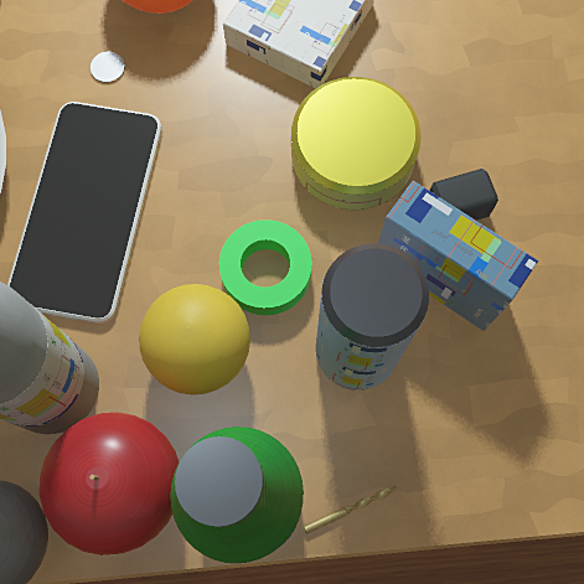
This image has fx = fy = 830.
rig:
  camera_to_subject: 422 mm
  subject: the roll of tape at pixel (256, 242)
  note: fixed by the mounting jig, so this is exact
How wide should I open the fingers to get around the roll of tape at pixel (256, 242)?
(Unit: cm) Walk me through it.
Distance = 42.2 cm (as stated)
Endpoints: (220, 267), (310, 267)
Size in the image = 310 - 220 = 90 px
True size = distance * size in the image / focal length = 42.2 * 90 / 830 = 4.6 cm
